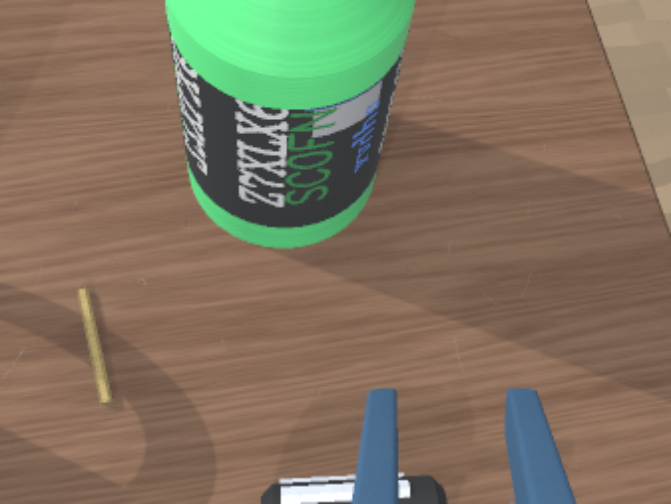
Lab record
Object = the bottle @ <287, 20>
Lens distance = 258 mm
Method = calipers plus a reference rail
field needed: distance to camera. 258 mm
